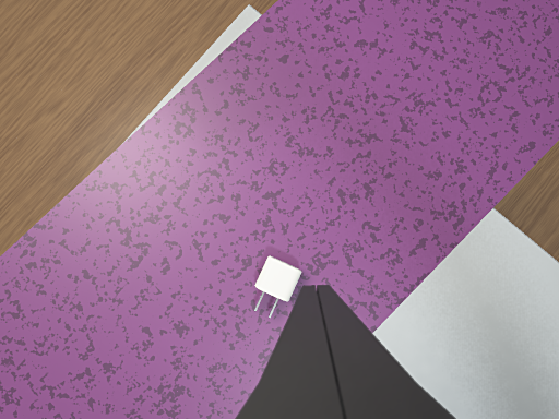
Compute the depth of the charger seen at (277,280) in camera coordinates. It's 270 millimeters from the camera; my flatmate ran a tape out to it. That's 270 millimeters.
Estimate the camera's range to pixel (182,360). 282 millimeters from the camera.
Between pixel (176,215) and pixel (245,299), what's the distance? 83 millimeters
